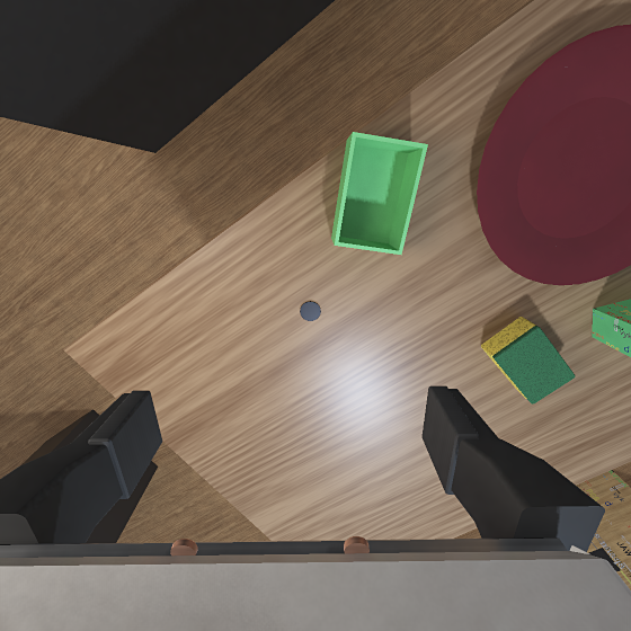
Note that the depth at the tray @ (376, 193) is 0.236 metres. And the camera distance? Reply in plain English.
It's 0.236 metres, as stated.

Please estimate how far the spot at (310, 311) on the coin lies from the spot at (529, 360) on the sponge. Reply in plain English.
It comes to 0.183 metres.

